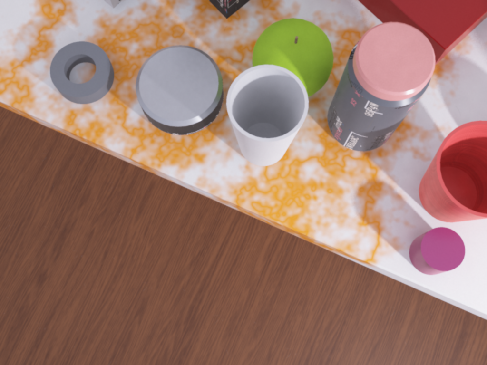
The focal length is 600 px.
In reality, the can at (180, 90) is 0.08 m wide.
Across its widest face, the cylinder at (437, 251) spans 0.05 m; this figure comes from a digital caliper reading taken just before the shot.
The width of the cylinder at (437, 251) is 0.05 m.
